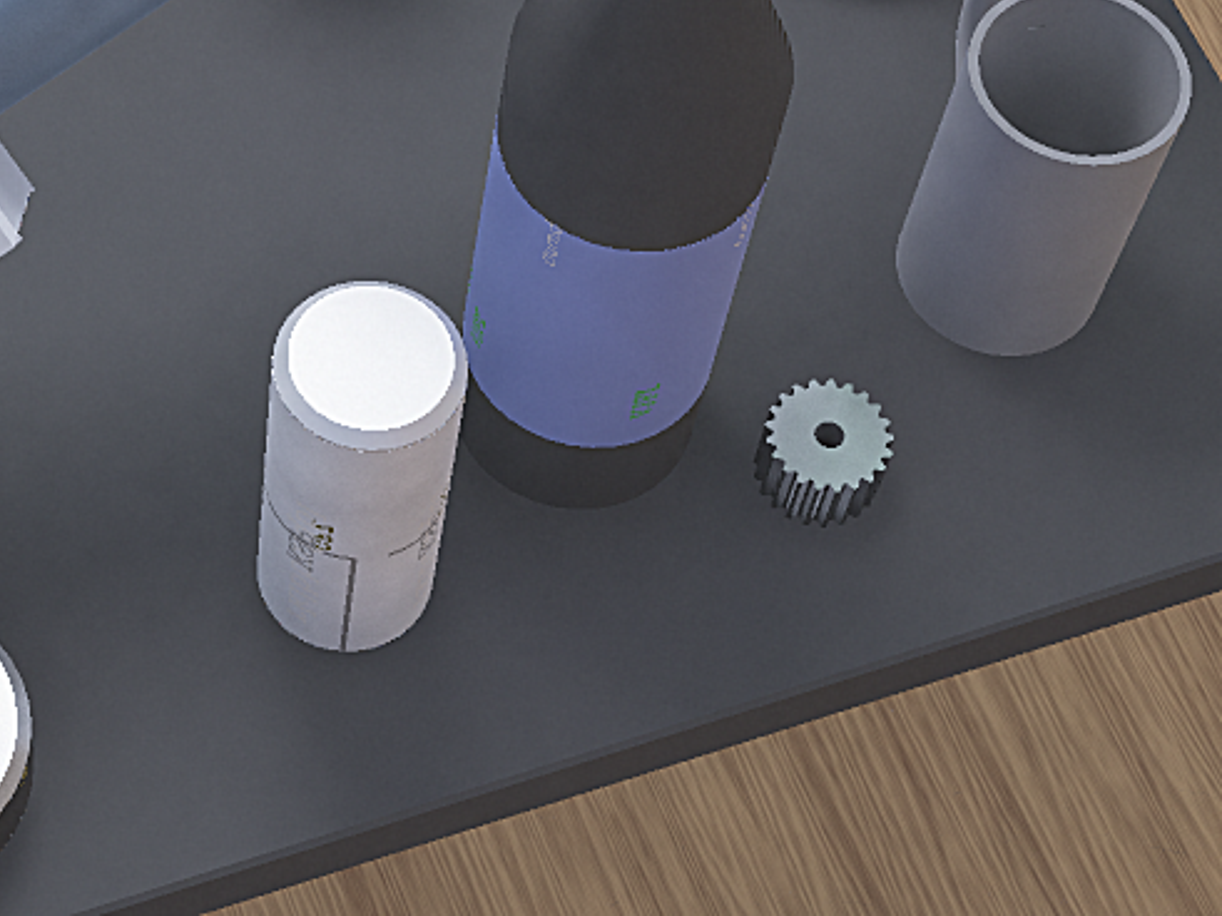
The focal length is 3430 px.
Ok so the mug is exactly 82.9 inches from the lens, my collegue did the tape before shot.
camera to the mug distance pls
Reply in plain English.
The camera is 82.9 inches from the mug.
